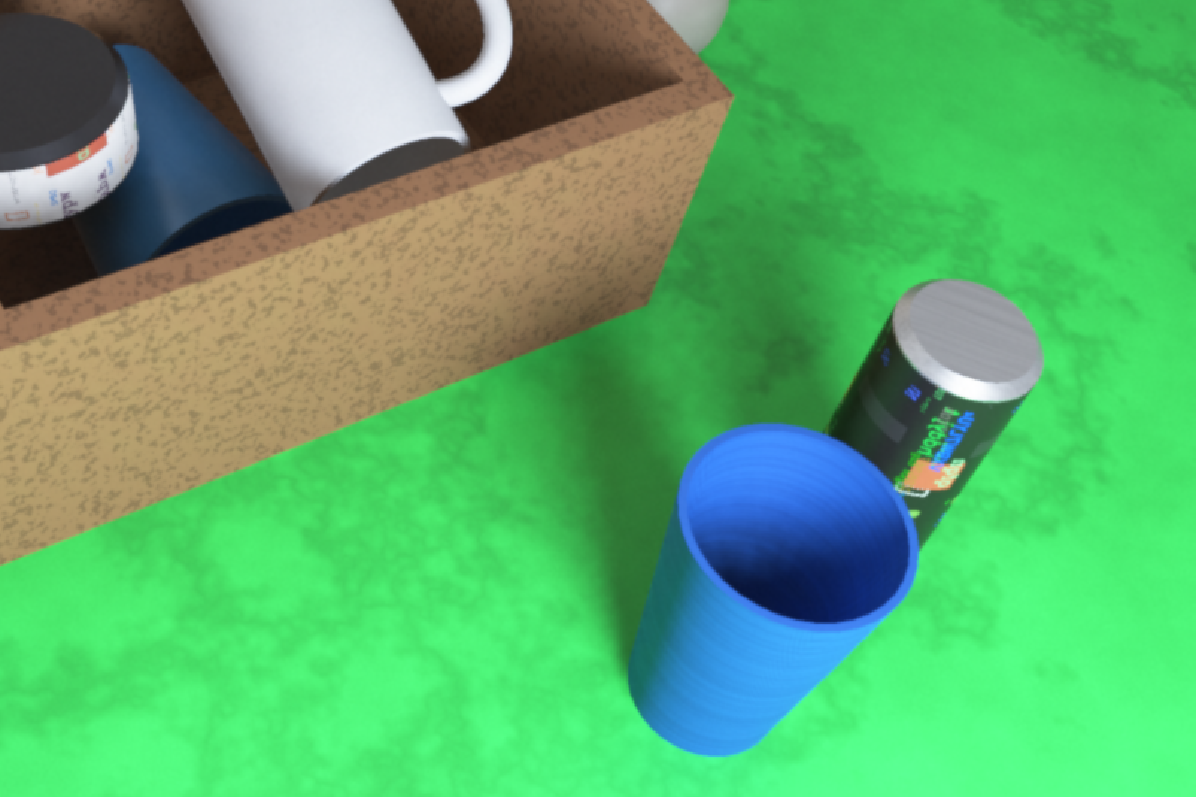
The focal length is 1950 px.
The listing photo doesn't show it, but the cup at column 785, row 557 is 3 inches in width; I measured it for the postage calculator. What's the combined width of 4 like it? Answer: It works out to 12 inches.
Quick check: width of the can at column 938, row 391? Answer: 2 inches
